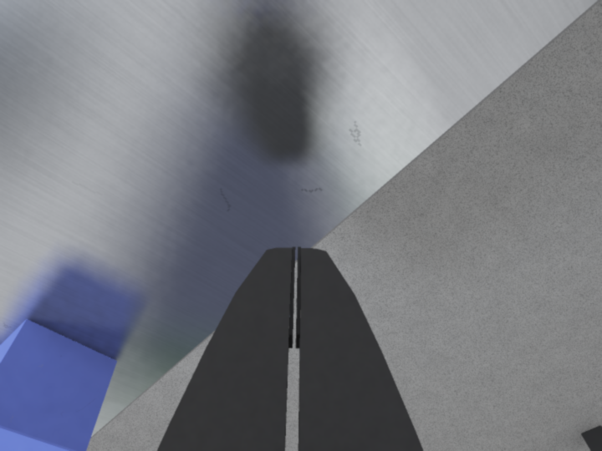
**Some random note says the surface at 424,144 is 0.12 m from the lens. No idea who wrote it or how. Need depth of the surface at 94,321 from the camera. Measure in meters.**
~0.178 m

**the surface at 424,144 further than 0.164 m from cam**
no

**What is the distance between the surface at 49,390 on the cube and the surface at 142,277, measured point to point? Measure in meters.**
~0.057 m

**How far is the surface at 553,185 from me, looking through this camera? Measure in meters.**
~1.022 m

